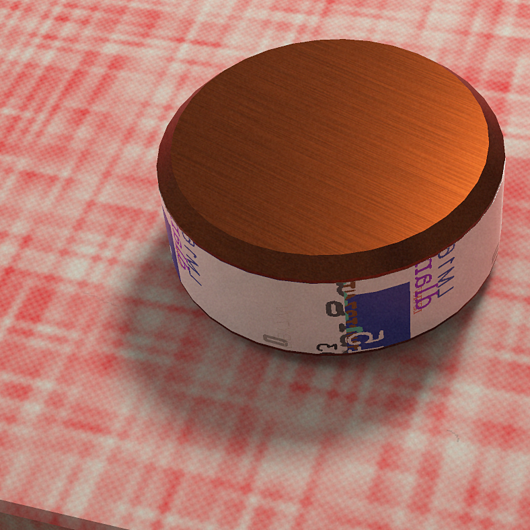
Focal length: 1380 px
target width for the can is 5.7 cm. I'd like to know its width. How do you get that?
Depth ≈ 32.7 cm
Opposite edges: (160, 197), (502, 197)
Span in pixels = 502 − 160 = 342 px
Physical span = depth × span in pixels / focal length = 32.7 × 342 / 1380 = 8.1 cm
